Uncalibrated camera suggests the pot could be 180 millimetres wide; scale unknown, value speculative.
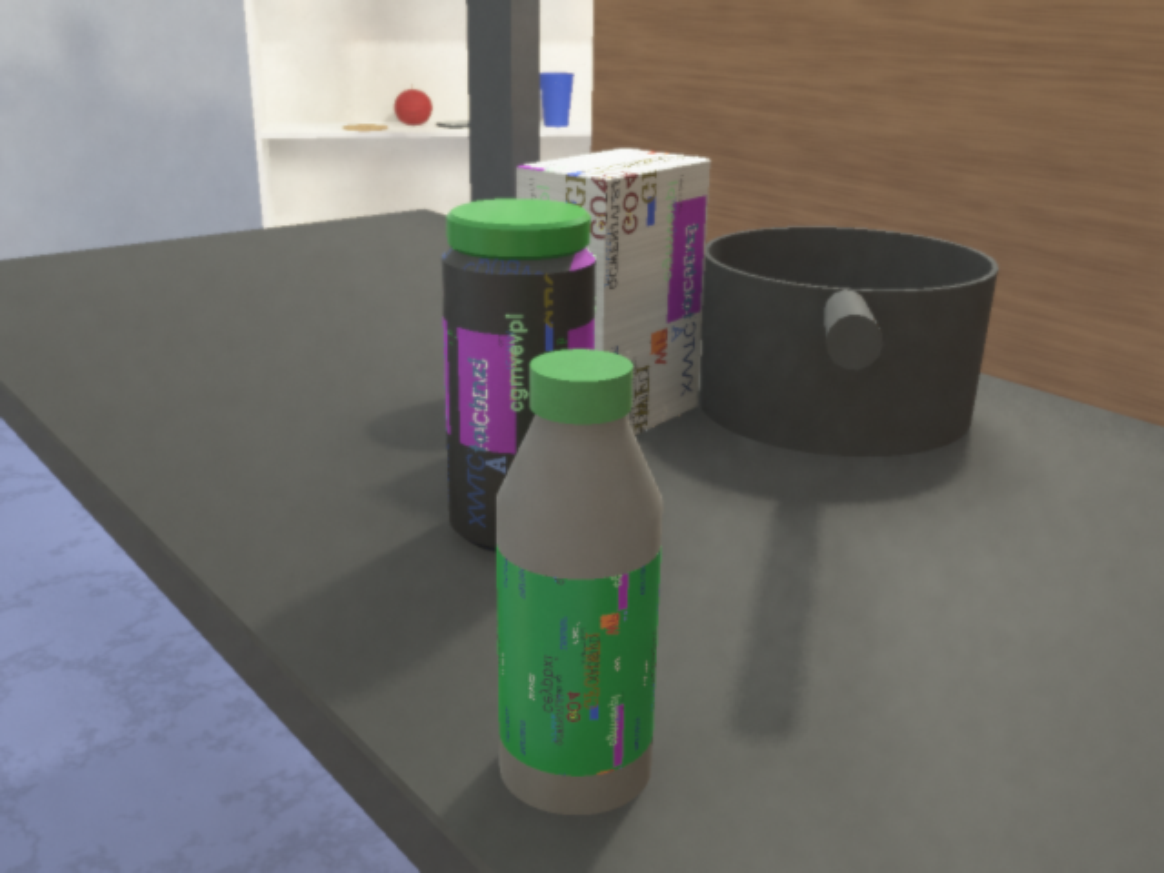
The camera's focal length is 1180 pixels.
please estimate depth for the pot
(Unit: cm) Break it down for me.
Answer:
Physical size ~ 15.9 cm
Endpoints: (702, 329), (983, 353)
Size in pixels = sqrt((983 - 702)**2 + (353 - 329)**2) = 282 px
Depth = focal length * physical size / size in pixels = 1180 * 15.9 / 282 = 66.5 cm
